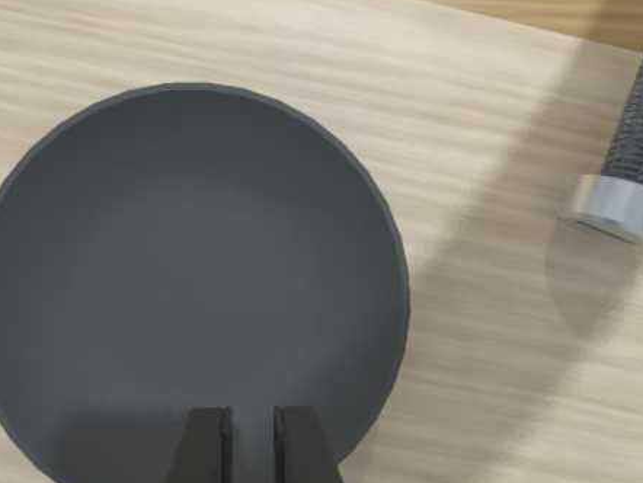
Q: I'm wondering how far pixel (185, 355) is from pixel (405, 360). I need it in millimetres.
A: roughly 96 mm
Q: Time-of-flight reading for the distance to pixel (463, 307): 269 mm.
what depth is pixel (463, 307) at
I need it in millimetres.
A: It's 269 mm away.
